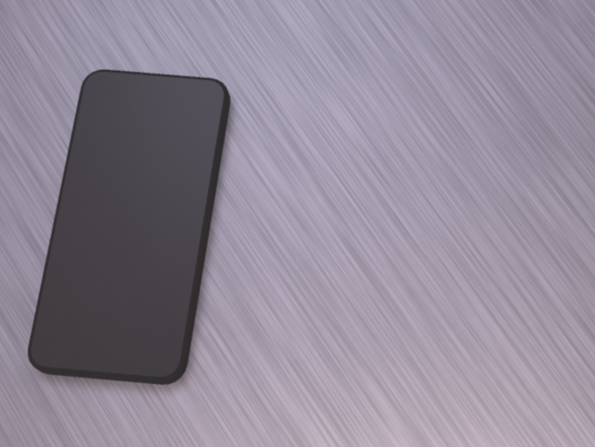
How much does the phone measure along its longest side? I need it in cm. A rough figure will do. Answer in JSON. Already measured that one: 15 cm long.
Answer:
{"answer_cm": 15}
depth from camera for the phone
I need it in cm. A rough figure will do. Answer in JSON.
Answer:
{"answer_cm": 67}
